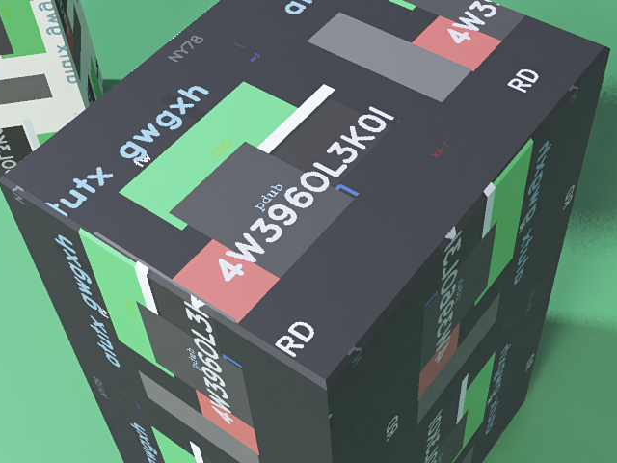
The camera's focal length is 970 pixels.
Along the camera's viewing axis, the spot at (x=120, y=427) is 21.2cm out.
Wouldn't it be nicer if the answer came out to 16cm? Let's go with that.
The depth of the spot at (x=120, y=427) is 21.2cm.
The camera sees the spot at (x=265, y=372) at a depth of 13.7cm.
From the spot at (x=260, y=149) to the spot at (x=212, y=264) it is 2.4cm.
